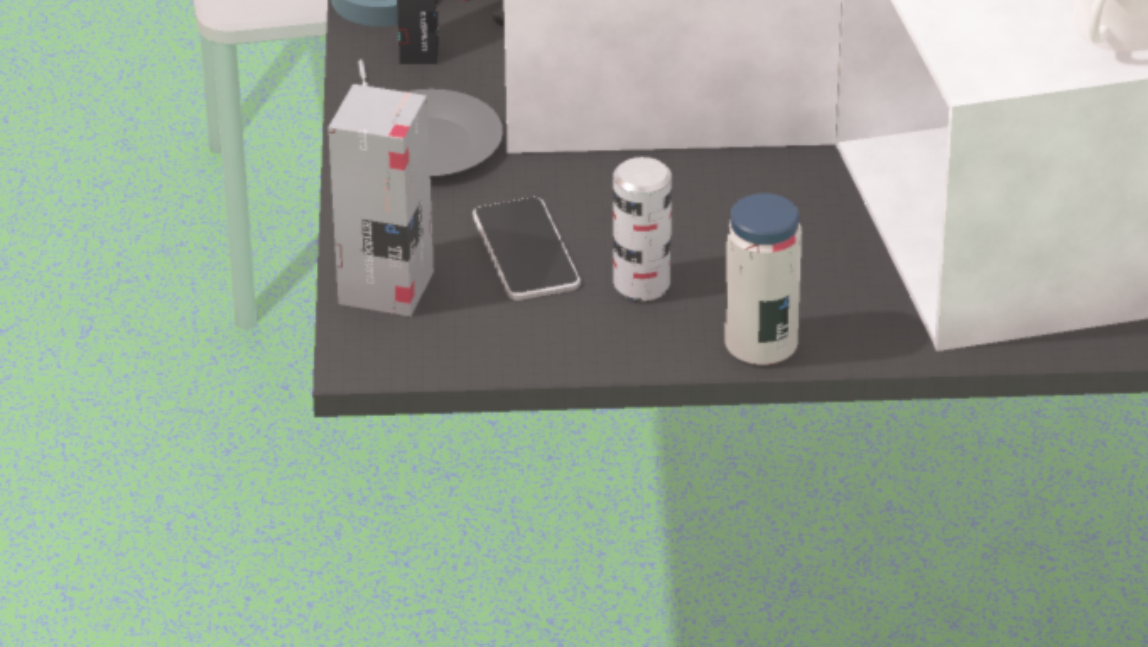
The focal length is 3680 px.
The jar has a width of 0.2 feet.
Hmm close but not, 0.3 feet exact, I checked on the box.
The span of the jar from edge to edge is 0.3 feet.
